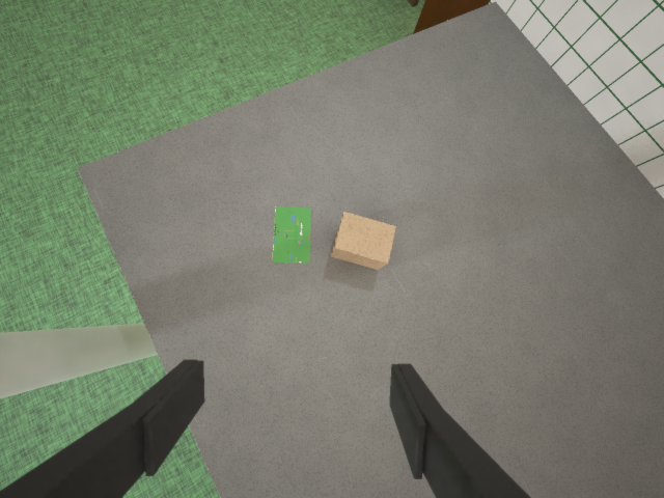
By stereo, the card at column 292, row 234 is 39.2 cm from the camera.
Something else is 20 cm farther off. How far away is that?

59.2 cm

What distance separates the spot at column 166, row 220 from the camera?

38.2 cm

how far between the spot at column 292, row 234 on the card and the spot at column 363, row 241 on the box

11.2 cm

